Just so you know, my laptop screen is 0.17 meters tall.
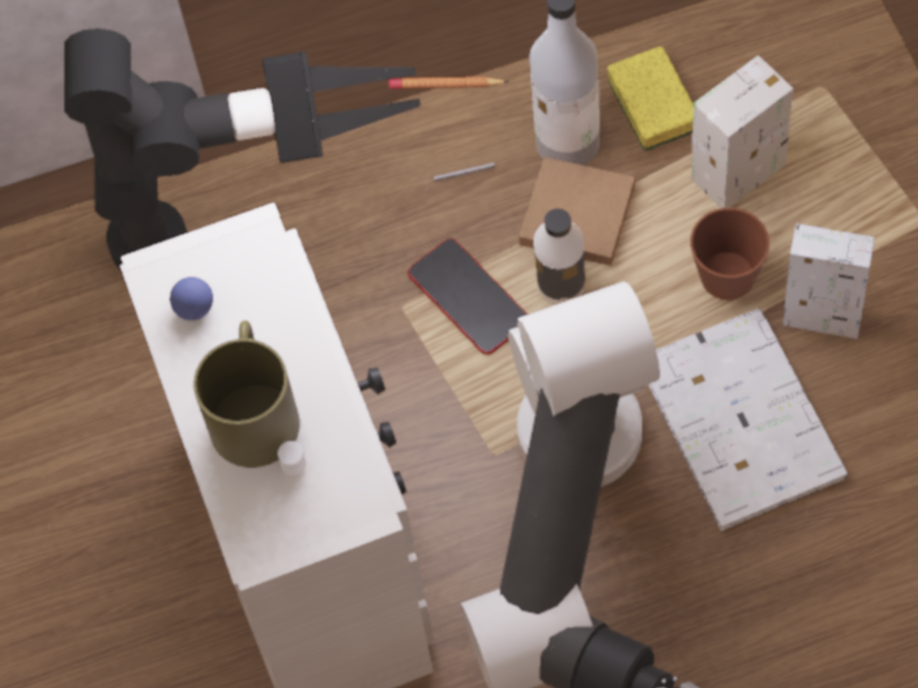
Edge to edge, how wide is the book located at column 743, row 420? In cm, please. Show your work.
Distance ≈ 279.2 cm
Opposite edges: (681, 448), (802, 388)
Size in pixels = sqrt((802 - 681)^2 + (448 - 388)^2) = 135 px
Focal length ≈ 2520 px
Actual size = distance * size in pixels / focal length = 279.2 * 135 / 2520 = 15.0 cm
